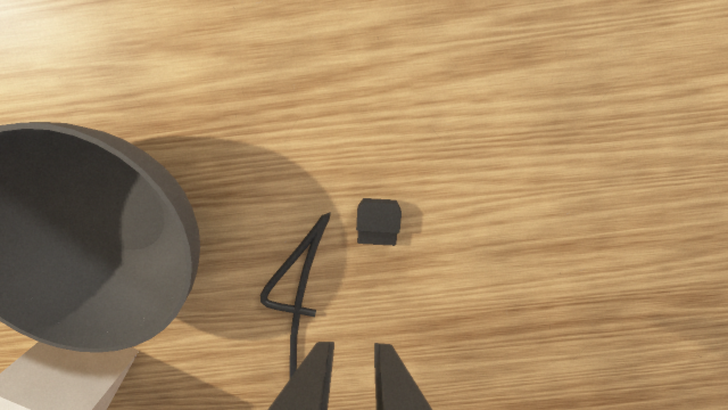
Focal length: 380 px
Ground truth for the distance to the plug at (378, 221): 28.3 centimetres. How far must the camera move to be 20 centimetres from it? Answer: It works out to 8.3 centimetres.
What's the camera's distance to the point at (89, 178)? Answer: The depth is 28.1 centimetres.
